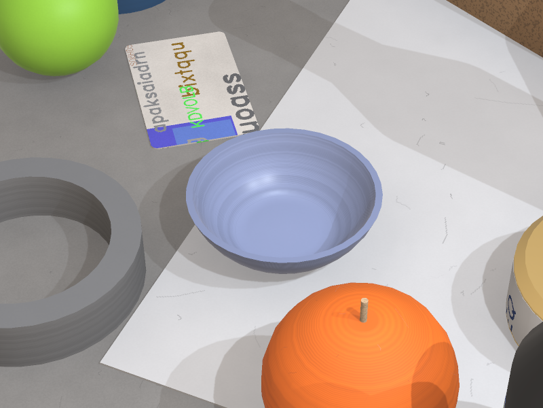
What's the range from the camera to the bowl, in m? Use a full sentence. The depth of the bowl is 0.58 meters.
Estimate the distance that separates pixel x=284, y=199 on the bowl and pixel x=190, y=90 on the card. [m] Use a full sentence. The vector from pixel x=284, y=199 on the bowl to pixel x=190, y=90 on the card has a length of 0.098 meters.
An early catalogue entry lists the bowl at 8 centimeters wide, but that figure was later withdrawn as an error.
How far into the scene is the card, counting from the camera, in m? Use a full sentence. In camera coordinates, the card has a depth of 0.646 meters.
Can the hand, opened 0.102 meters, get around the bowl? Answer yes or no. Yes.
